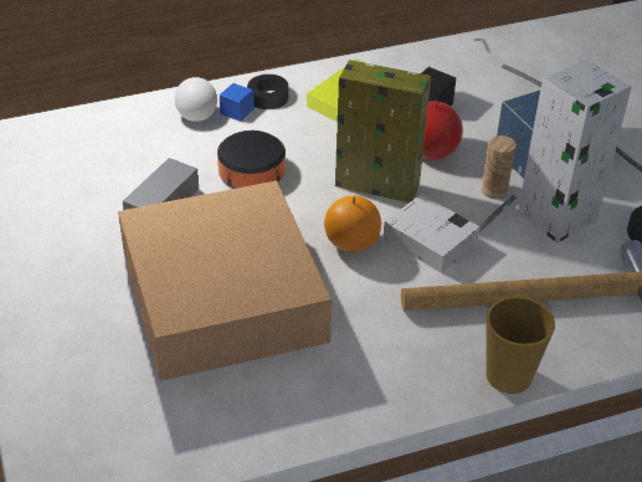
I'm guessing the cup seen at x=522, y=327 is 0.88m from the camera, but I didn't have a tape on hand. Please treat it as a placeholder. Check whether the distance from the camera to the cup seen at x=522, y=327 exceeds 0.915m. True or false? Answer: true
